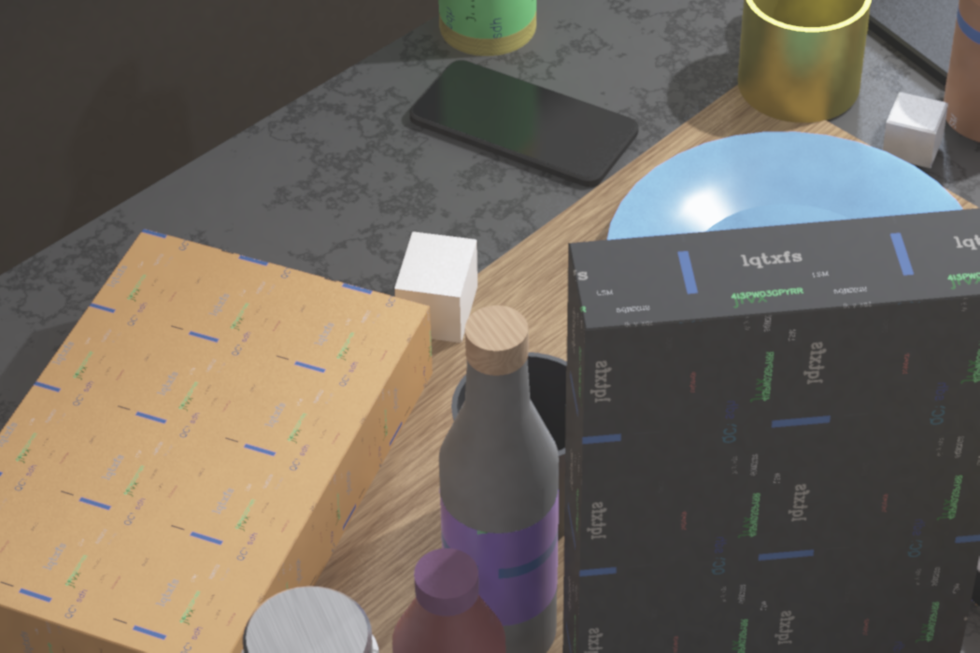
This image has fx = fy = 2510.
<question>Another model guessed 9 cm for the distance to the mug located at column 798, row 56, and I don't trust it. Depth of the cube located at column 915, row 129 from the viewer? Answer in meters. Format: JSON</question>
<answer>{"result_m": 1.58}</answer>
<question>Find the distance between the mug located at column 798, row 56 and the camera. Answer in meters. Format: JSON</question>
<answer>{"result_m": 1.59}</answer>
